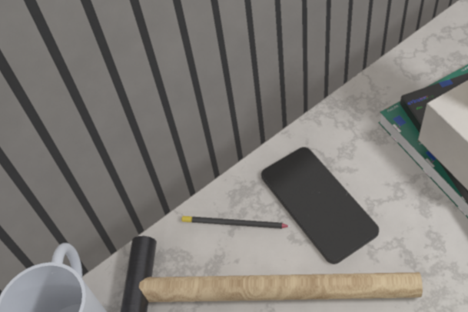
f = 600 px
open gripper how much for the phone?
roughly 2.7 inches
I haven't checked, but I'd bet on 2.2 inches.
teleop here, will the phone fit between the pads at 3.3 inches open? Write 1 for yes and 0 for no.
1
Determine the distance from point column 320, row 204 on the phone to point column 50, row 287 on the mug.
roughly 11.5 inches
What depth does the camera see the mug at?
roughly 22.9 inches
